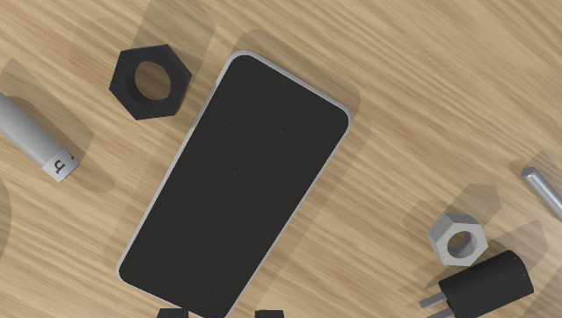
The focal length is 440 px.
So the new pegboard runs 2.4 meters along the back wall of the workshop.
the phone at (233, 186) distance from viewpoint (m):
0.23
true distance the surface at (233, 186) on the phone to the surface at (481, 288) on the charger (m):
0.15
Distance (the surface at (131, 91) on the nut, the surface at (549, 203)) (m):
0.229
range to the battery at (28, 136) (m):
0.21
